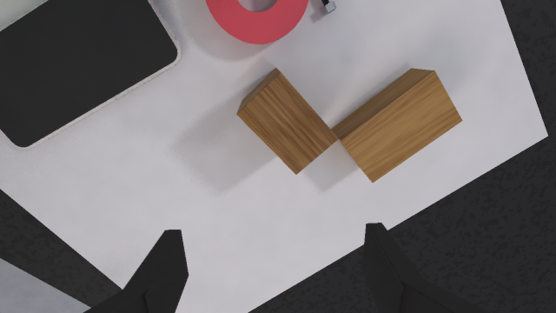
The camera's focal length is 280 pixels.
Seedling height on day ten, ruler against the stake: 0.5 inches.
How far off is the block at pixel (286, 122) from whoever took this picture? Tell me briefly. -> It's 7.2 inches away.
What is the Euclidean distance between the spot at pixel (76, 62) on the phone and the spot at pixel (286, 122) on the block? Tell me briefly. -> Around 6.4 inches, point to point.
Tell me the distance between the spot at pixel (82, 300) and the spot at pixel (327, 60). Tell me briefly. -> Close to 13.4 inches.
